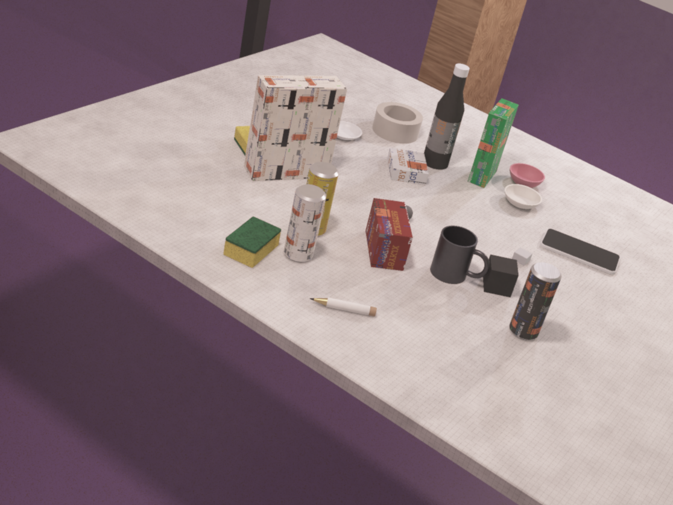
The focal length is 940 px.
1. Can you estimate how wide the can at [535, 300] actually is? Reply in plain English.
Something like 0.05 metres.
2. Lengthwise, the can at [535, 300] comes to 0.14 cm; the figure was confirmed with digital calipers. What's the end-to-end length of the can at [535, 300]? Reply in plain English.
It looks closer to 0.14 metres, so I'd double-check that 0.14 cm.
